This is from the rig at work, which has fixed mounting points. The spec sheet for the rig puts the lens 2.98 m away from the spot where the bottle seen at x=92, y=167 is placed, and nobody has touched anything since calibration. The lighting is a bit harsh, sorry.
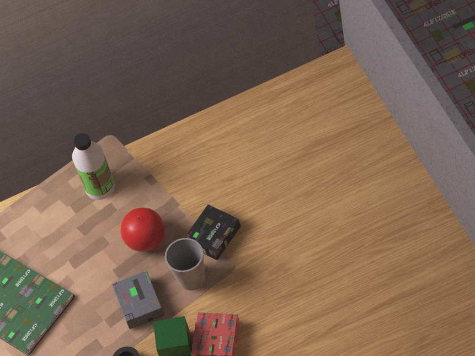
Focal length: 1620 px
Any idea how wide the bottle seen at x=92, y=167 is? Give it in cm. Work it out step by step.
Depth ≈ 298.0 cm (given)
Edge pixels: (77, 171), (106, 160)
Apparent size = √((106 − 77)² + (171 − 160)²) = 31 px
Actual size = depth × apparent size ÷ focal length = 298.0 × 31 ÷ 1620 = 5.7 cm
